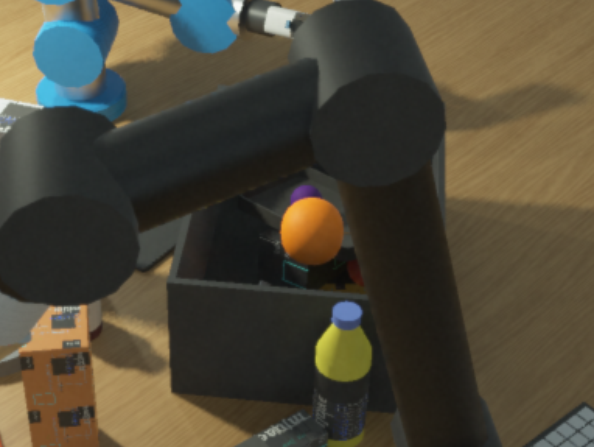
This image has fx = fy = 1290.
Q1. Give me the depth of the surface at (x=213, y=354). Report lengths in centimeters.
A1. 144.8

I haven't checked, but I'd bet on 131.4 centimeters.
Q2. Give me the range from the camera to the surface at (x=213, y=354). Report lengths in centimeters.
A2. 144.8

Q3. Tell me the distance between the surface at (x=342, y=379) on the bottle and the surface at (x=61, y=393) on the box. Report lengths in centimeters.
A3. 29.4

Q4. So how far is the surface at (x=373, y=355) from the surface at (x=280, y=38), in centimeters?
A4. 84.7

